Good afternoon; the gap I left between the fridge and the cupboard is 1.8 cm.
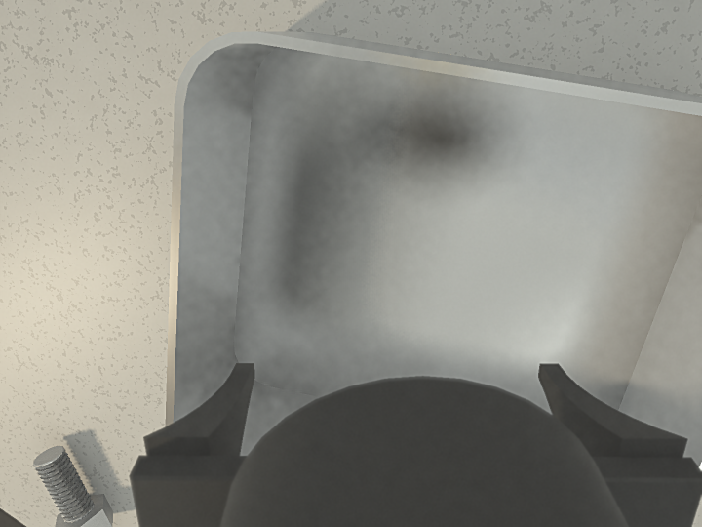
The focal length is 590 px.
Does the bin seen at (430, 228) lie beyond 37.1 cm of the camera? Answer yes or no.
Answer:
no
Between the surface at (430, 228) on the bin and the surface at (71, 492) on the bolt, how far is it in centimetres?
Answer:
28.6
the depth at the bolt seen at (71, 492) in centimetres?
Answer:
37.7
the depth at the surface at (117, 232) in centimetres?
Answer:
32.6
